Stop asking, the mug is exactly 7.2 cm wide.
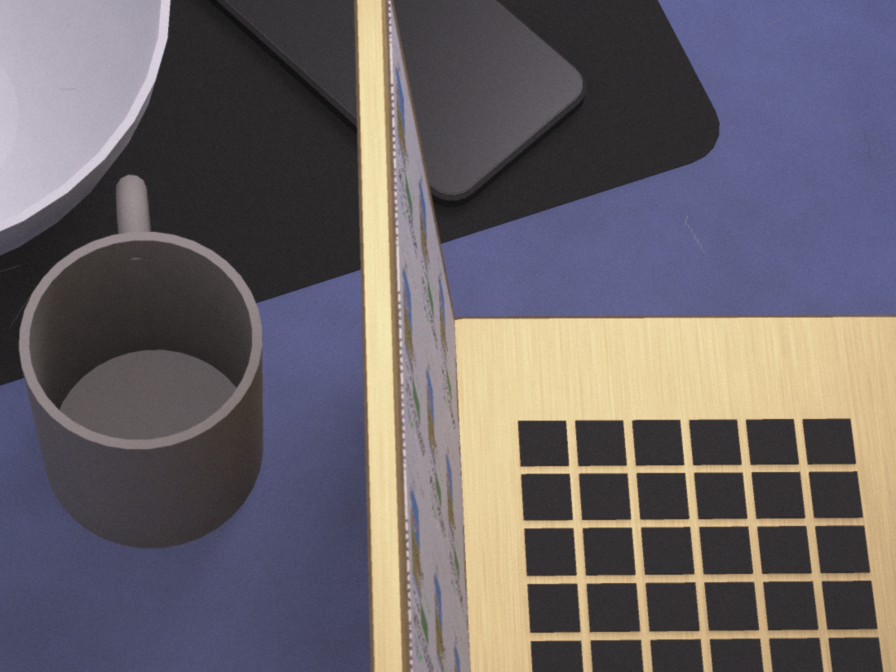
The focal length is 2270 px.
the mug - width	7.2 cm
